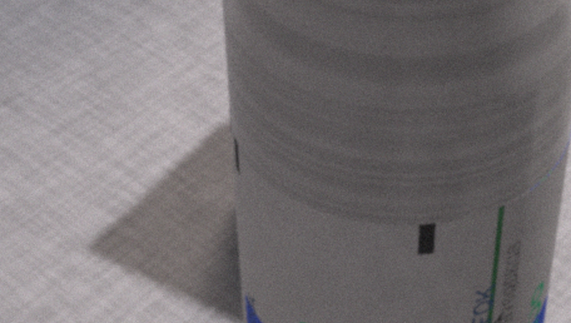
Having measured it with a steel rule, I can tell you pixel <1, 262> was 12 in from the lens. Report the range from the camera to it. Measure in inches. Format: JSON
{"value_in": 12}

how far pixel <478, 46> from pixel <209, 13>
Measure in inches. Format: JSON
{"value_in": 8.4}

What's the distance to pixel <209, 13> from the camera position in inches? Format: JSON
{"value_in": 14.6}

